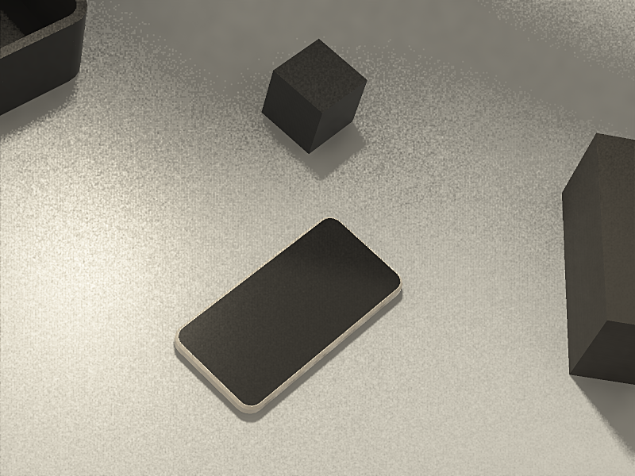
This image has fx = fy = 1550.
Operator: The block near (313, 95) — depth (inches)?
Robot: approx. 40.2 inches
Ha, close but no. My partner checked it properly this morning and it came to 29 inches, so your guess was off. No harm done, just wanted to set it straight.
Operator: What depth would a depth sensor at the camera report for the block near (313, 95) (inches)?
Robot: 29 inches
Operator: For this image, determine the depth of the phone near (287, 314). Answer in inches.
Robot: approx. 27.5 inches
